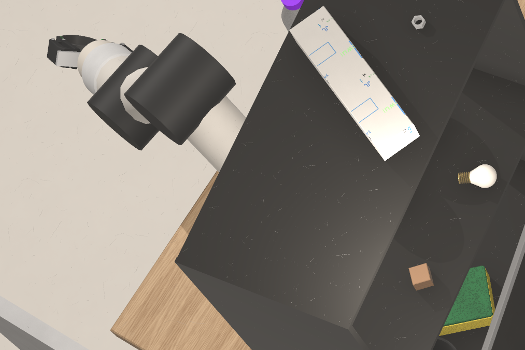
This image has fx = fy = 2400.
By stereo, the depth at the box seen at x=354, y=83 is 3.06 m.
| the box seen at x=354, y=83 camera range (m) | 3.06 |
